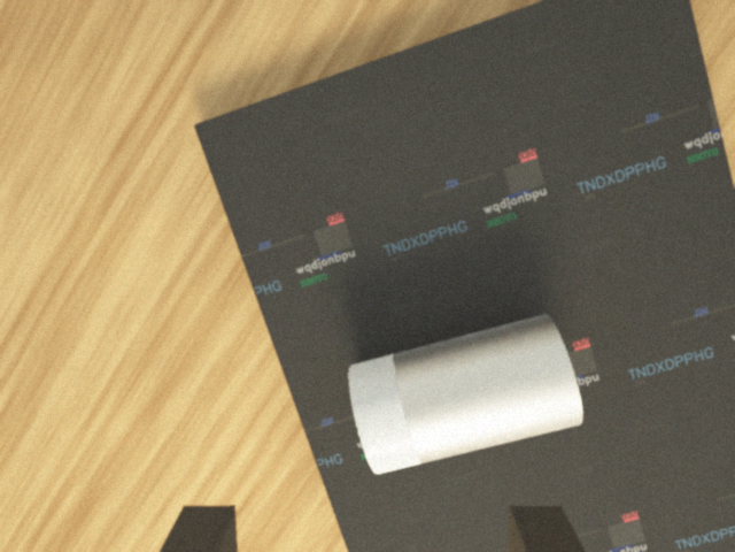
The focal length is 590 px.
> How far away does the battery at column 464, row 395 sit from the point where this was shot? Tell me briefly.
Somewhere near 161 millimetres.
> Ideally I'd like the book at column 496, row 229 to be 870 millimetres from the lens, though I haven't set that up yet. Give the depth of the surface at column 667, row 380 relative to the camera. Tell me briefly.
190 millimetres, roughly.
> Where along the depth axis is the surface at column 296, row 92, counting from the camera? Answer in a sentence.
The camera is 182 millimetres from the surface at column 296, row 92.
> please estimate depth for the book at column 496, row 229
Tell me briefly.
185 millimetres or so.
